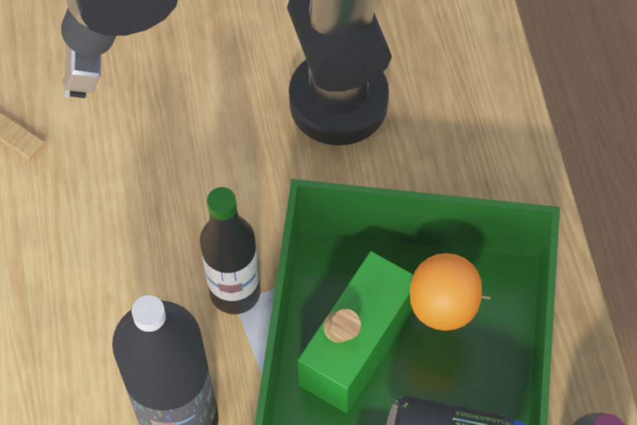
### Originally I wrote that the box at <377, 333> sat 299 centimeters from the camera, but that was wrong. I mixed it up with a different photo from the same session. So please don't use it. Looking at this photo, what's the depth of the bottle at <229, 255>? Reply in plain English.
Along the camera's viewing axis, the bottle at <229, 255> is 159 centimeters out.

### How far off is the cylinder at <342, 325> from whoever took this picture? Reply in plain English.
Along the camera's viewing axis, the cylinder at <342, 325> is 159 centimeters out.

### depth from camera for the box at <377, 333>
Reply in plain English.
Along the camera's viewing axis, the box at <377, 333> is 162 centimeters out.

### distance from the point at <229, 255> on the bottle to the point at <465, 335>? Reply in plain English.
The vector from the point at <229, 255> on the bottle to the point at <465, 335> has a length of 30 centimeters.

